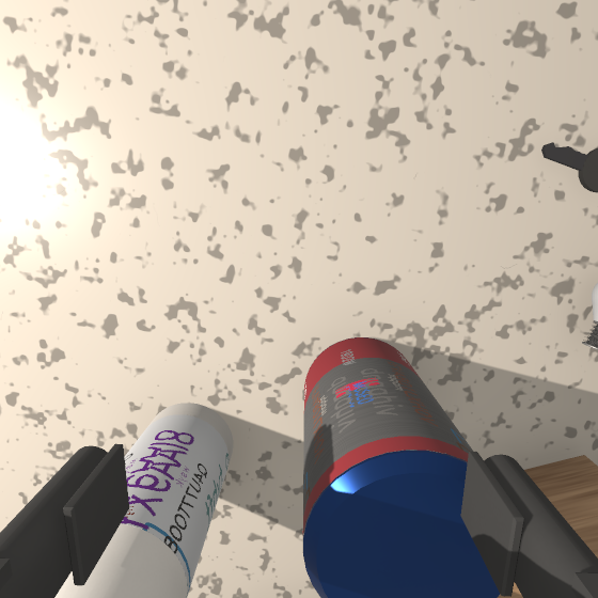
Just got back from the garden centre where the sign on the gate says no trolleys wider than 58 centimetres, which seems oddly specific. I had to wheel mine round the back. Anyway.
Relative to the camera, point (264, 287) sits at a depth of 22.5 centimetres.
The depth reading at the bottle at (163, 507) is 15.8 centimetres.
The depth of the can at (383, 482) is 11.1 centimetres.
